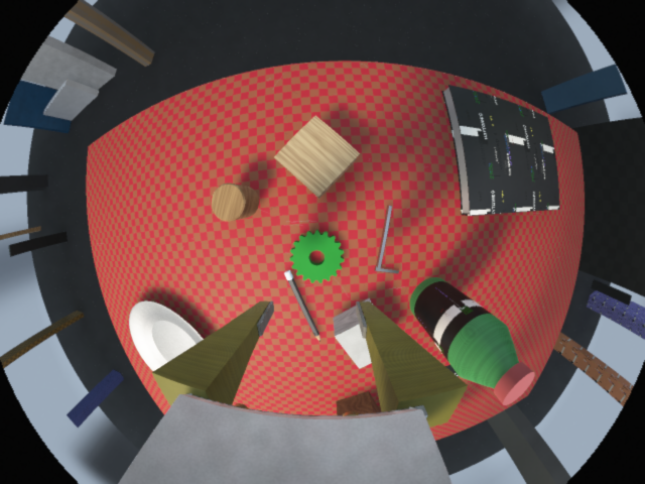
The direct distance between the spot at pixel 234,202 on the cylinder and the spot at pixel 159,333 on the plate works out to 26 cm.
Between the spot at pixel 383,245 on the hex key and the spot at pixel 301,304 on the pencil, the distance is 11 cm.
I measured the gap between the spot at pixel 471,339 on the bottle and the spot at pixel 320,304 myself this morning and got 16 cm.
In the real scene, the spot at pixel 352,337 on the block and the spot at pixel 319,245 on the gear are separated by 10 cm, point to point.
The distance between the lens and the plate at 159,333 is 24 cm.
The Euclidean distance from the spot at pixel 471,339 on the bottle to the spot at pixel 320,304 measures 16 cm.
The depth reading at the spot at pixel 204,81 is 75 cm.
